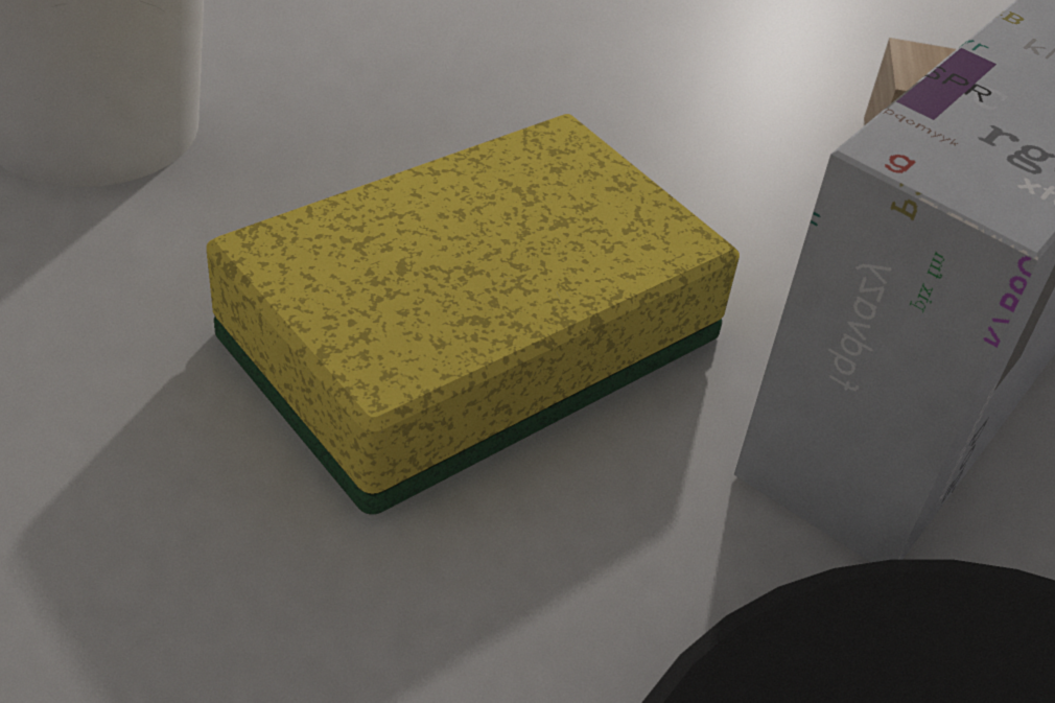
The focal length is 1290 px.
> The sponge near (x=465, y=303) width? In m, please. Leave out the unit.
0.072
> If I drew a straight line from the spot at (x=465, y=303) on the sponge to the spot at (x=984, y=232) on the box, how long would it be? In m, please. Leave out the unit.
0.114
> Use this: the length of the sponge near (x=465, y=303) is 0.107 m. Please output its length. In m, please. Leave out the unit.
0.107
